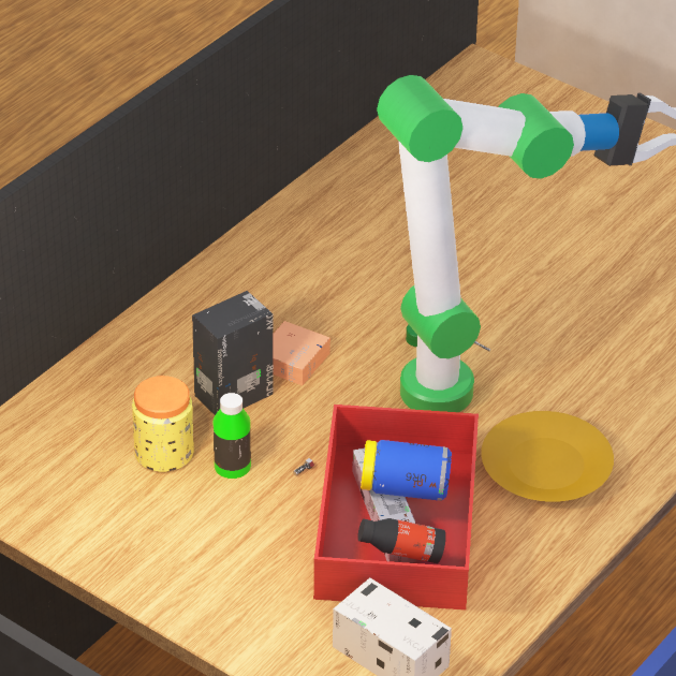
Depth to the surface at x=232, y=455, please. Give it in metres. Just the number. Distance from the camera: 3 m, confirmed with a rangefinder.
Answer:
3
